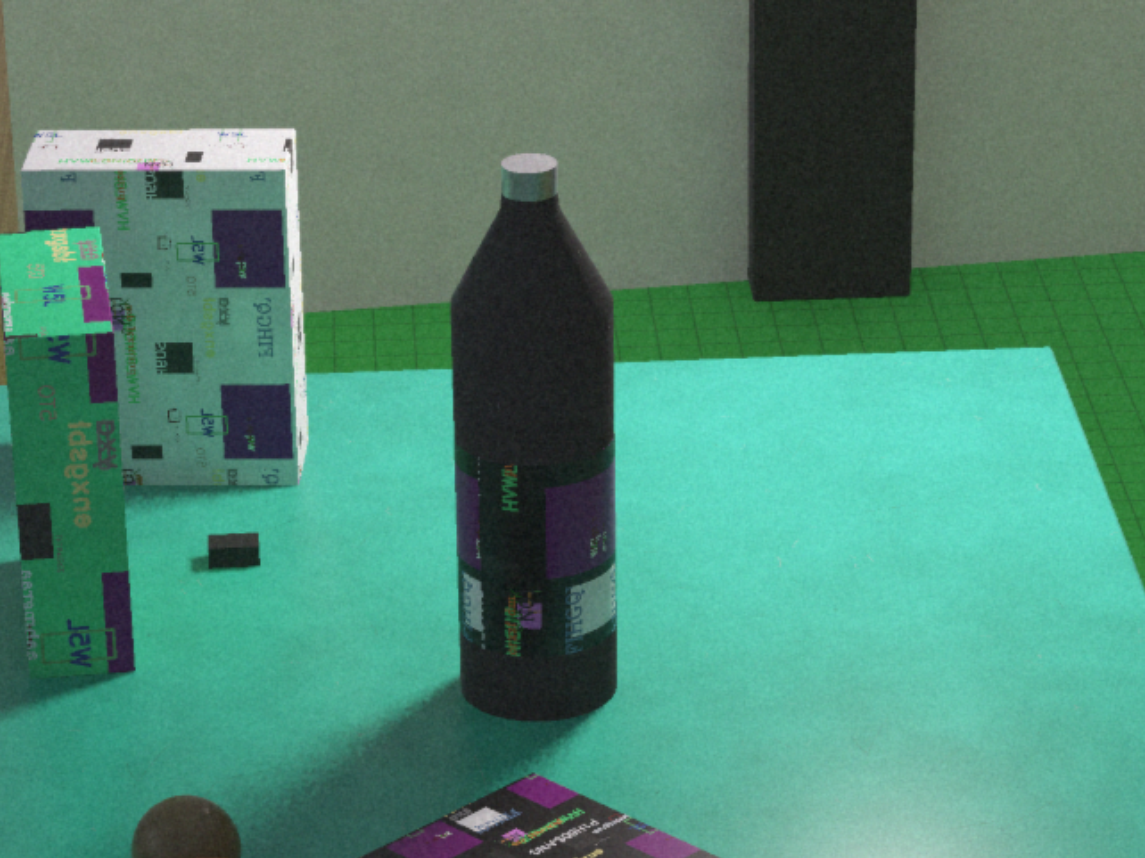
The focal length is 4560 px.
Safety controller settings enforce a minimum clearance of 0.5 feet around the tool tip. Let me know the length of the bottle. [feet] about 1 foot
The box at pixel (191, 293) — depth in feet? about 9 feet
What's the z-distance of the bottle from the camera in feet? about 8 feet
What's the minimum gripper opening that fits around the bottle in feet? about 0.3 feet
